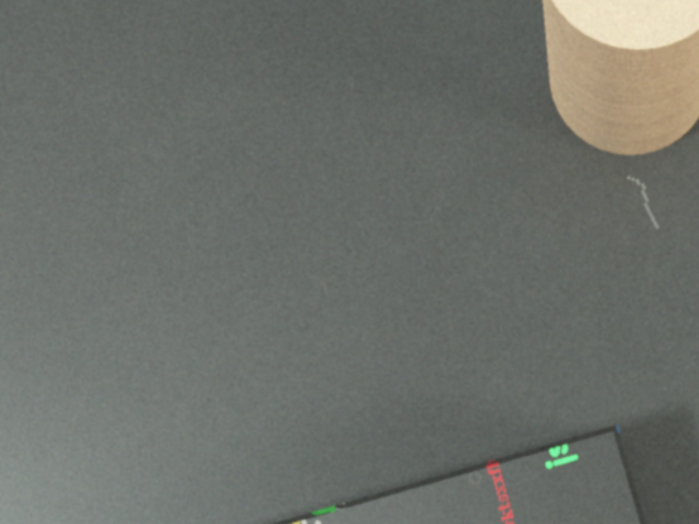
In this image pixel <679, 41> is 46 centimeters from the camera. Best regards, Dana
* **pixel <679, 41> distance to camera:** 46 centimeters
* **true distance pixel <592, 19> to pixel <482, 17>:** 12 centimeters
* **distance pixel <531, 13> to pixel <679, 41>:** 12 centimeters
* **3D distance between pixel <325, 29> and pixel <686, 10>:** 13 centimeters
